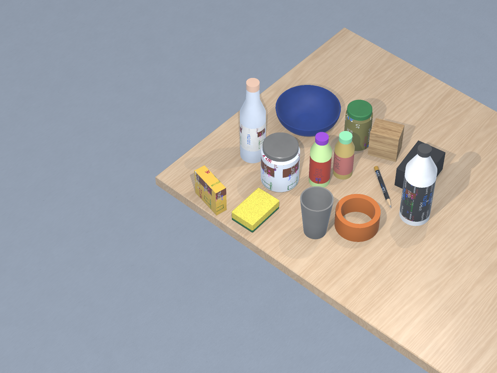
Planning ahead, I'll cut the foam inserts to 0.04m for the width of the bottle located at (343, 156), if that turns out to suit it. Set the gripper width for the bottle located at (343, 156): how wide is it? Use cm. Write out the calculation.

Distance from the camera ~ 270.4 cm
Edge pixels: (334, 154), (353, 156)
Span in pixels = sqrt((353 - 334)**2 + (156 - 154)**2) = 19 px
Focal length ~ 1190 px
Actual span = distance from the camera * span in pixels / focal length = 270.4 * 19 / 1190 = 4.3 cm
